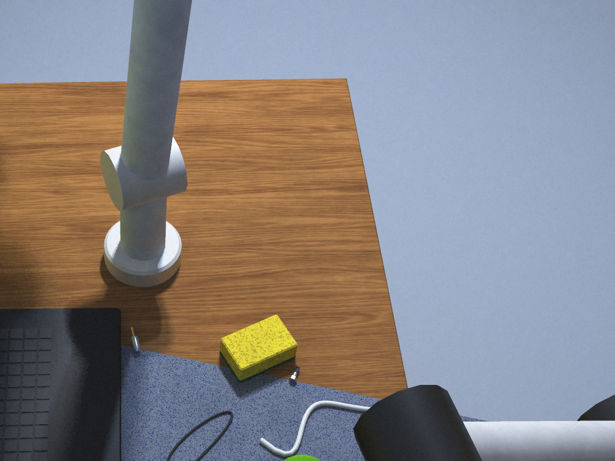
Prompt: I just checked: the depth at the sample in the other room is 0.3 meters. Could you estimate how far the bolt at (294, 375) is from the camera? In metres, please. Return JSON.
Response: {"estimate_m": 1.8}

